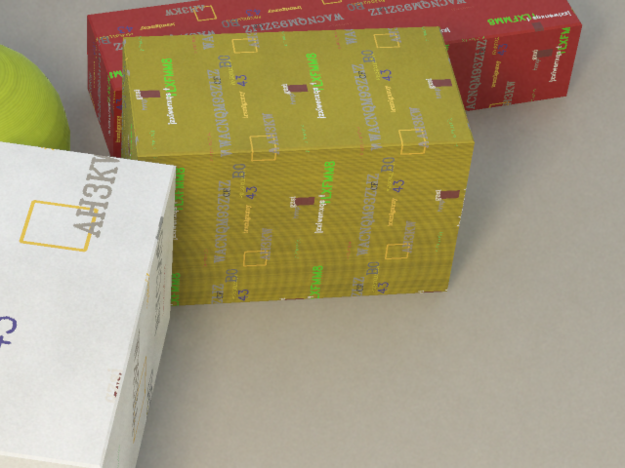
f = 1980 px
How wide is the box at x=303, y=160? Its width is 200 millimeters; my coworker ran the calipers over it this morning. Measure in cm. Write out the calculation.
Actual size ≈ 20.0 cm (from the question)
Answer: 20.0 cm
